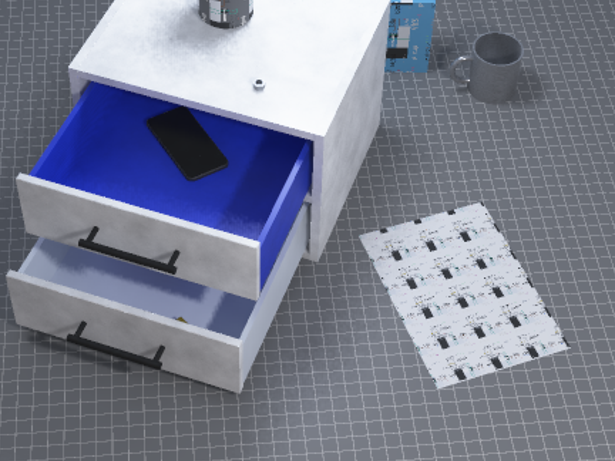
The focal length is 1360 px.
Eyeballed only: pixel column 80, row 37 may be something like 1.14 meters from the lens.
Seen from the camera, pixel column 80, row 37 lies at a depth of 2.36 meters.
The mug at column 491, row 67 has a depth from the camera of 2.22 meters.
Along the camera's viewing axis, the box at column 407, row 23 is 2.24 meters out.
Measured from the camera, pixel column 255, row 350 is 1.9 meters away.
